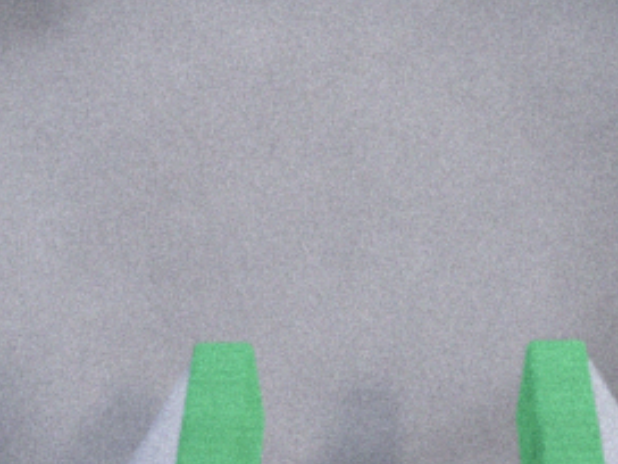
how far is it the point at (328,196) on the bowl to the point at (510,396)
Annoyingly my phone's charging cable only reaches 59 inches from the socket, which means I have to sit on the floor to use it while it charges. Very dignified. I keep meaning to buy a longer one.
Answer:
2.3 inches.
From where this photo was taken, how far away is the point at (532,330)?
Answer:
7.7 inches.
